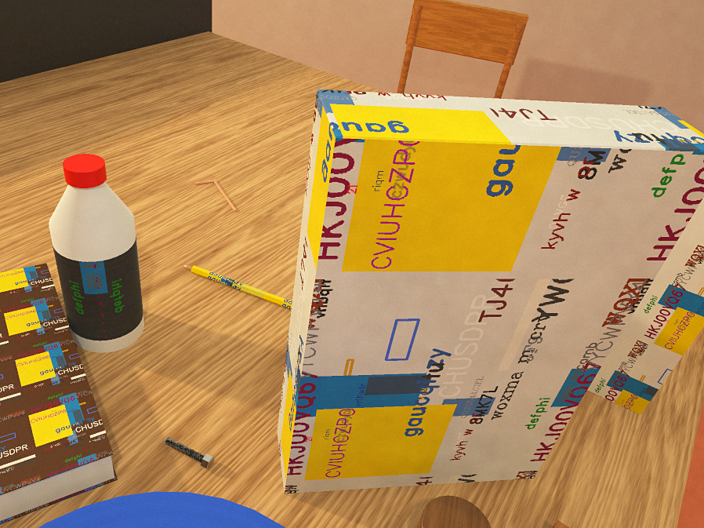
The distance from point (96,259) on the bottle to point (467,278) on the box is 29 centimeters.
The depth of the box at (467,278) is 32 centimeters.
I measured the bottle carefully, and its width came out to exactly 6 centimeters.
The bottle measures 6 centimeters across.
